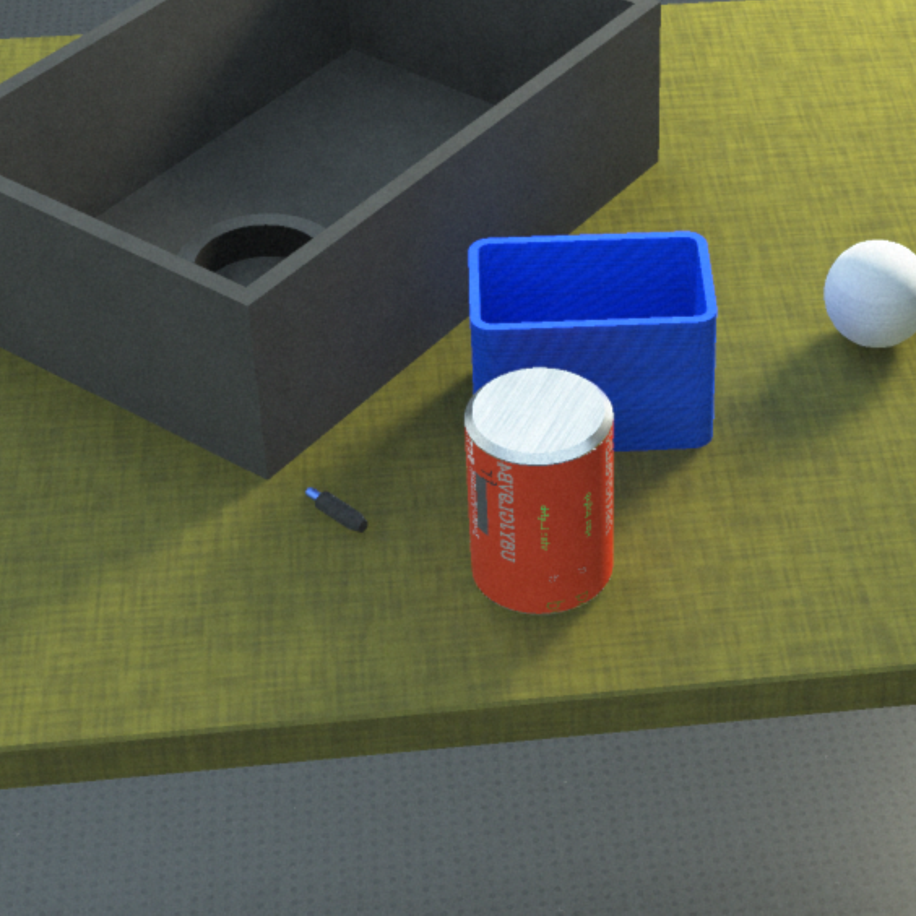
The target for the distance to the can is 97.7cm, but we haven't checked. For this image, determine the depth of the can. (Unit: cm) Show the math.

Real size ~ 12.6 cm
Opposite edges: (539, 369), (539, 614)
Size in the image = 614 - 369 = 245 px
Focal length ~ 2430 px
Depth = focal length * real size / size in the image = 2430 * 12.6 / 245 = 125.0 cm
